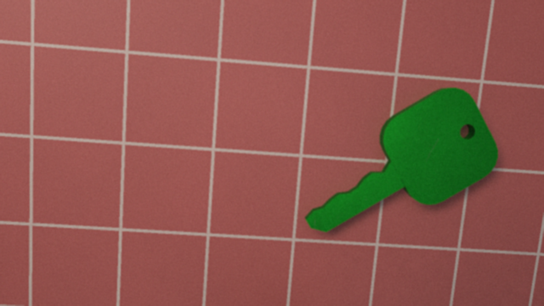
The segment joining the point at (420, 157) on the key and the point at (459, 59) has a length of 2.8 cm.
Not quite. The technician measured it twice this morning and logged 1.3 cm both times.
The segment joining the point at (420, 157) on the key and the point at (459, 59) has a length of 1.3 cm.
